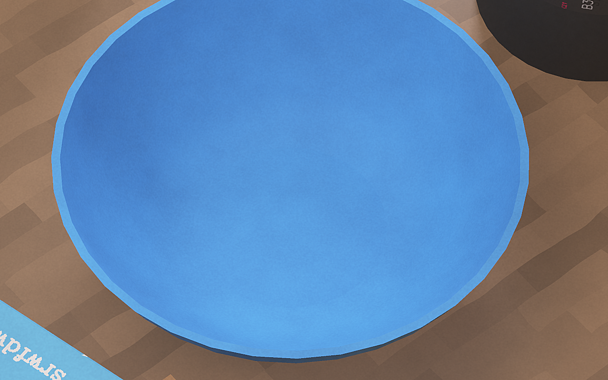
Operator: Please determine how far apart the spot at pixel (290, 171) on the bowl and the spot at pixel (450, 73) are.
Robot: 69 millimetres.
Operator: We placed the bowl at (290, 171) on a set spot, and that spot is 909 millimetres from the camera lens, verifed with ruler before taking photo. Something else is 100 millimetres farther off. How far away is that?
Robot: 1009 millimetres.
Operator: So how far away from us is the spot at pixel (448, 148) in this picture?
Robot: 897 millimetres.
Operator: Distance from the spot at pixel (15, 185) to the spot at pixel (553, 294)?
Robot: 199 millimetres.
